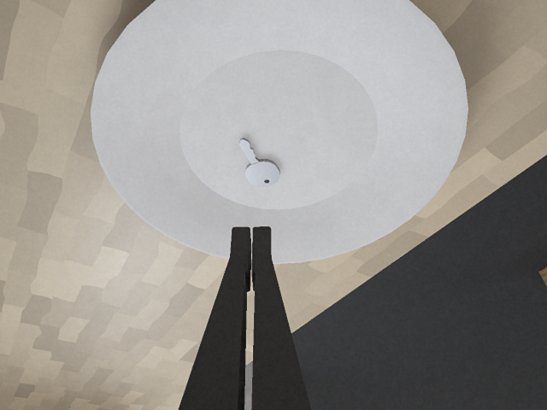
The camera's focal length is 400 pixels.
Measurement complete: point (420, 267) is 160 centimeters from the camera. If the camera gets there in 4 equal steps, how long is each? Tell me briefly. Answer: Going by the figure you gave, it's 40 centimeters.
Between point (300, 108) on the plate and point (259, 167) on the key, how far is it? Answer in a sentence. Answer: The direct distance between point (259, 167) on the key and point (300, 108) on the plate works out to 5.6 centimeters.
